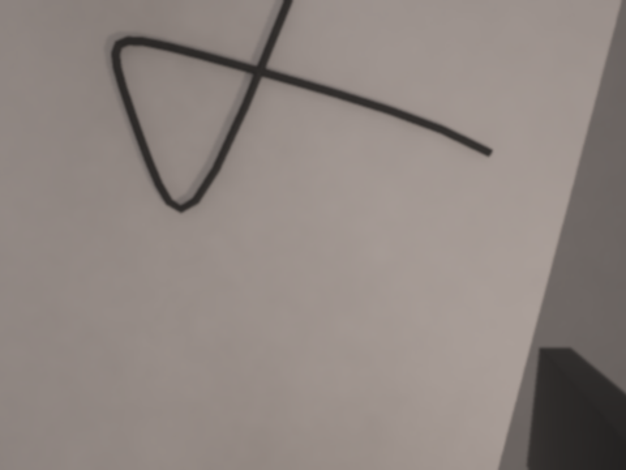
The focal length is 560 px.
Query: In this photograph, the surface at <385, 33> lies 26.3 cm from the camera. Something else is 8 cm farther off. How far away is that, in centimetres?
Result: That comes to 34.3 cm.
